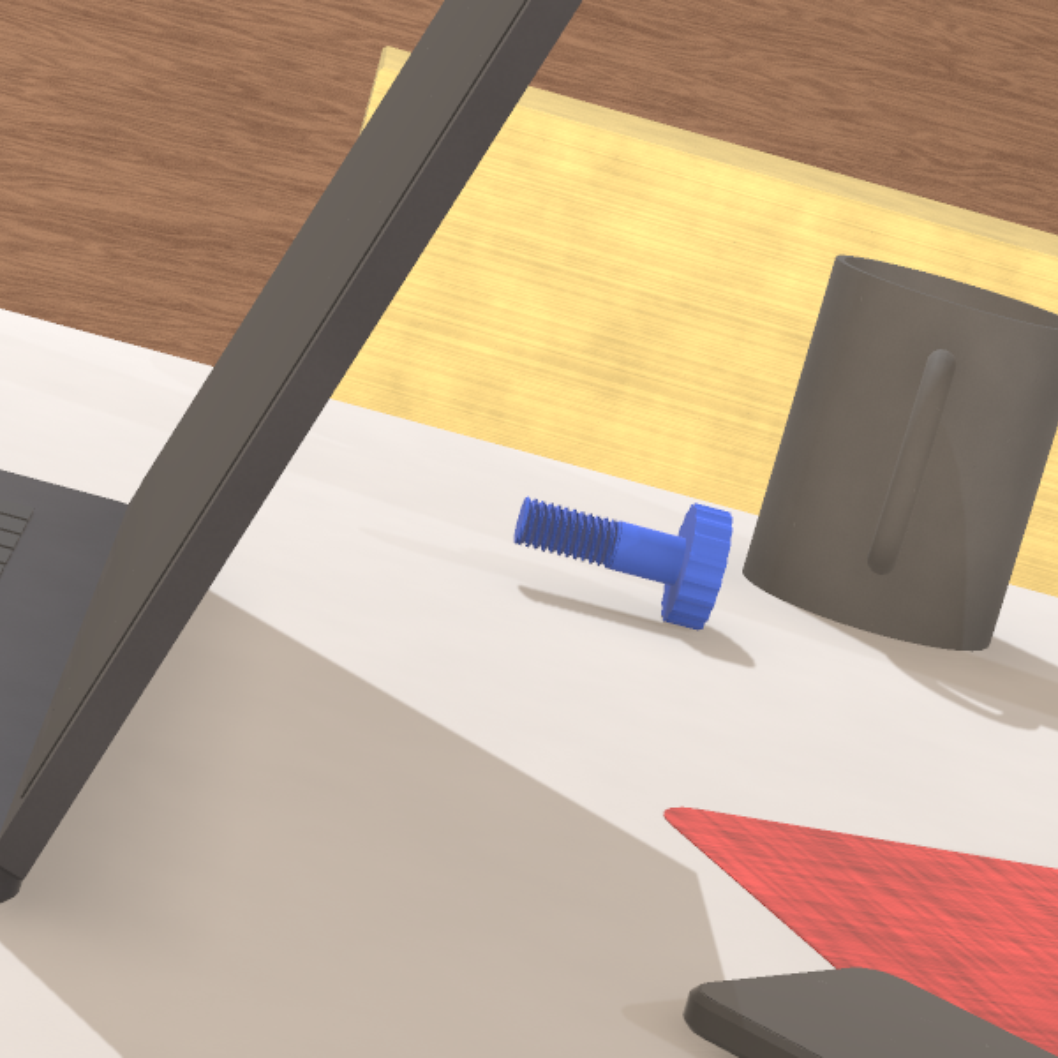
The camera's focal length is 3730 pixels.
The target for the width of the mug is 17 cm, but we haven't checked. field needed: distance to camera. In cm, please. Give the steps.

Real size: about 8.7 cm
Opposite edges: (788, 419), (1035, 493)
Size in the image = sqrt((1035 - 788)^2 + (493 - 419)^2) = 258 px
Distance = focal length * real size / size in the image = 3730 * 8.7 / 258 = 125.8 cm
